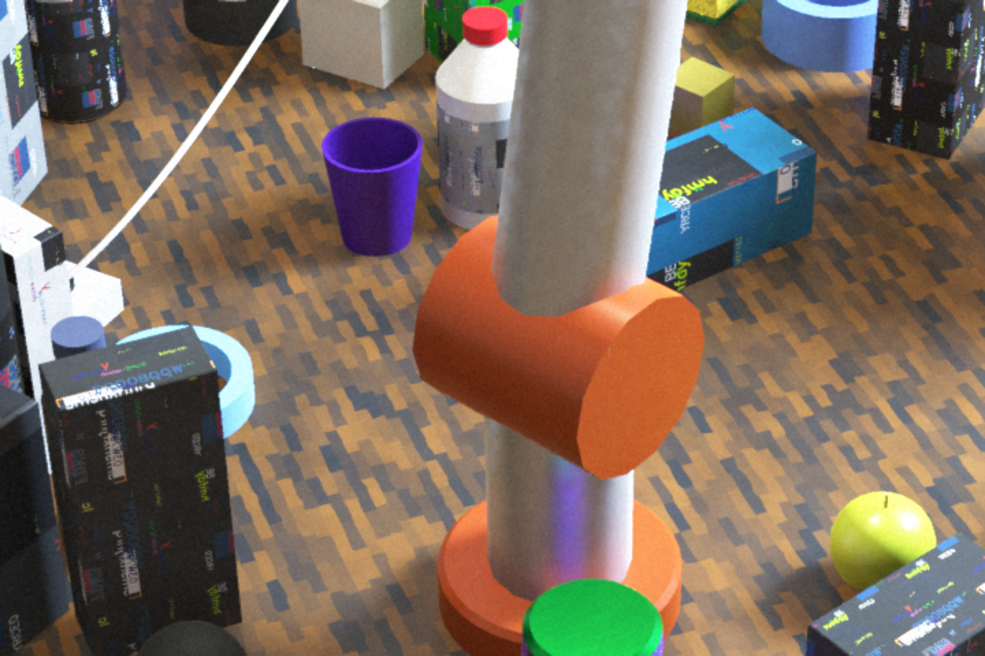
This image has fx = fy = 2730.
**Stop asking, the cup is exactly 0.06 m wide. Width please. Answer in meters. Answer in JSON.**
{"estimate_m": 0.06}

